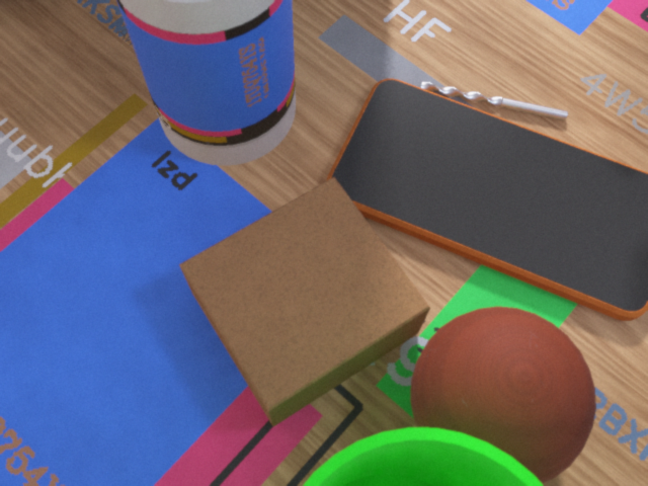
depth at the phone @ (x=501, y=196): 306 millimeters
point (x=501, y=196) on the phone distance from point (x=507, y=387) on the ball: 109 millimeters
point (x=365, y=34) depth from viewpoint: 349 millimeters
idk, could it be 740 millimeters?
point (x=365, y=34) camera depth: 349 millimeters
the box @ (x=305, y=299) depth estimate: 258 millimeters
